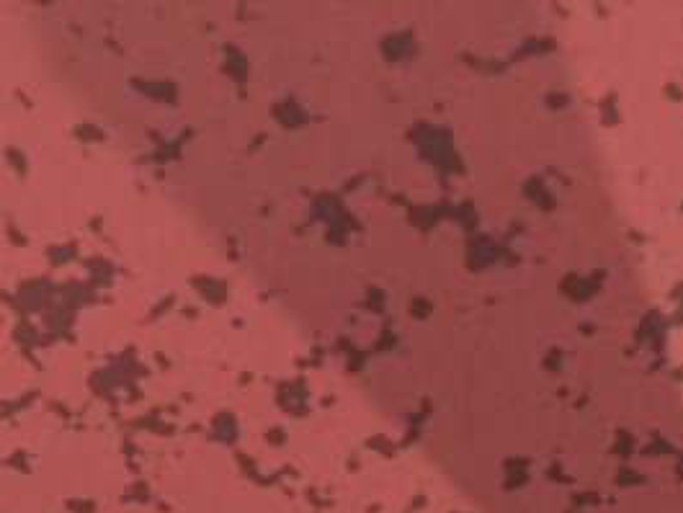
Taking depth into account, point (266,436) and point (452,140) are 3.3 cm apart.
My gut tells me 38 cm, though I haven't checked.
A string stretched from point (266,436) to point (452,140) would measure 3.3 cm.
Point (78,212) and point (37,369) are 1.6 cm apart.
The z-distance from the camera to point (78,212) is 10.4 cm.
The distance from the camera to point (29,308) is 10.7 cm.
